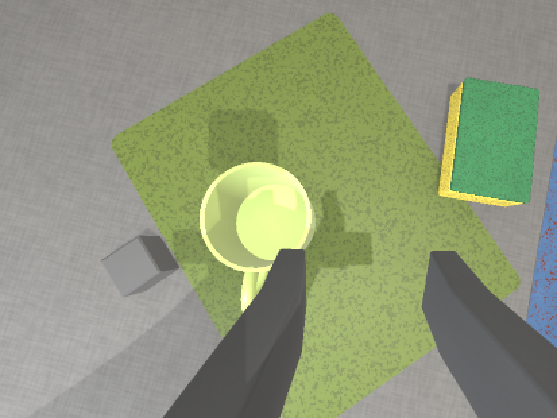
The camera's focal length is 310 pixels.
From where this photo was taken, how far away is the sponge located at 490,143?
24.1 centimeters
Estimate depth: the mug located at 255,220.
30.2 centimeters
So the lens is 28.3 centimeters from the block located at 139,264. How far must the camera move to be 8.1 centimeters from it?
20.2 centimeters
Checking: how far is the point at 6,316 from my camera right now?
33.7 centimeters
